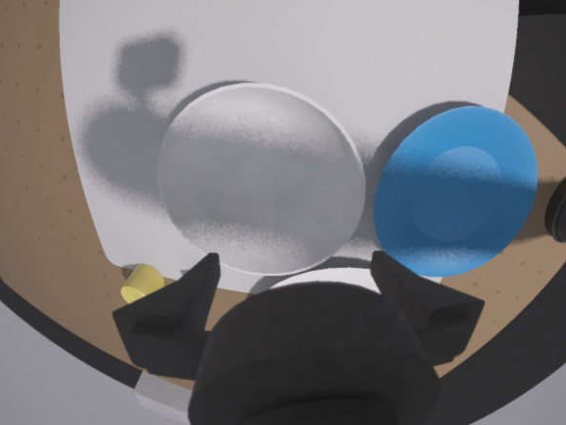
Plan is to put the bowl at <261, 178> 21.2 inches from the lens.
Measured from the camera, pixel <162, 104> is 8.9 inches away.
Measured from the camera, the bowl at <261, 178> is 9.9 inches away.
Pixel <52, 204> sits 12.5 inches from the camera.
